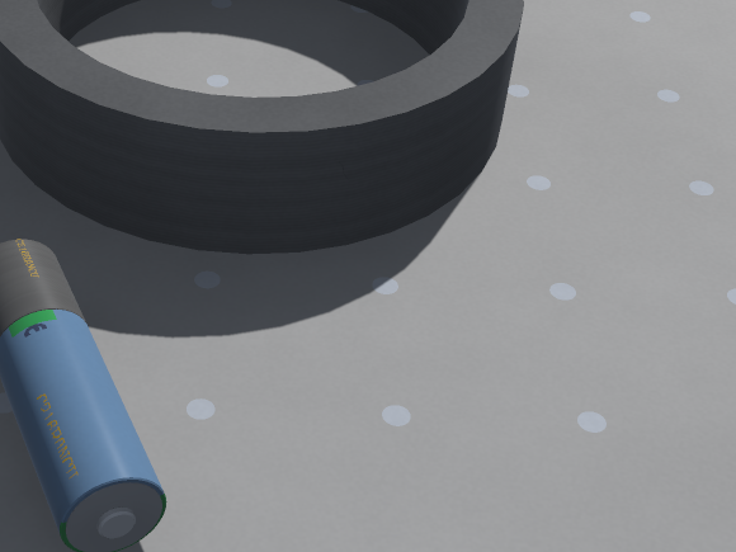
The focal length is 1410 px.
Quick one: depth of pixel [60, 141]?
roughly 225 mm
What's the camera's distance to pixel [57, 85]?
roughly 218 mm
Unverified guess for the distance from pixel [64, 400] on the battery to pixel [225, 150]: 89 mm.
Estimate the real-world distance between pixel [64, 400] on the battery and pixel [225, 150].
roughly 52 mm
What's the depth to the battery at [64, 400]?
roughly 182 mm
